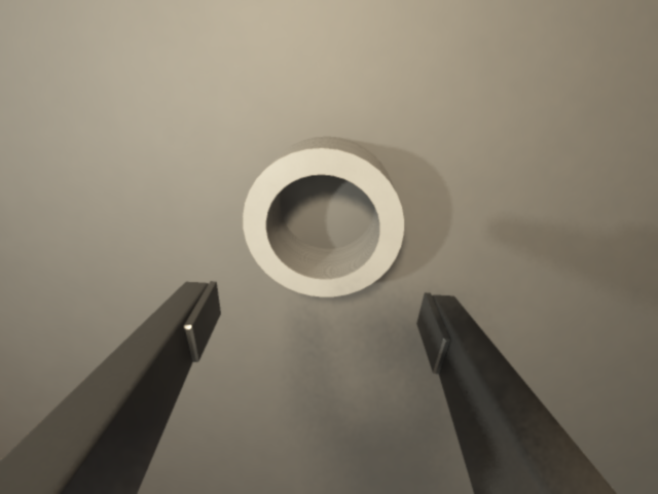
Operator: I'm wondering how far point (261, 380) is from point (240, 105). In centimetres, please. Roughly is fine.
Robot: roughly 28 centimetres
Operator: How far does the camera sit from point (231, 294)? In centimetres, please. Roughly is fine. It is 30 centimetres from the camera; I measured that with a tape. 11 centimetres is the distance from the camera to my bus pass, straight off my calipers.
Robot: 30 centimetres
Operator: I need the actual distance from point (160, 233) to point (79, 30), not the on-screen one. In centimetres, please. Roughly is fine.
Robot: roughly 15 centimetres
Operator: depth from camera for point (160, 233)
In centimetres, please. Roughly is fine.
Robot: roughly 27 centimetres
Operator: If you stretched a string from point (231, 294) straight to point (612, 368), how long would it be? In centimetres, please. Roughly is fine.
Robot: roughly 38 centimetres
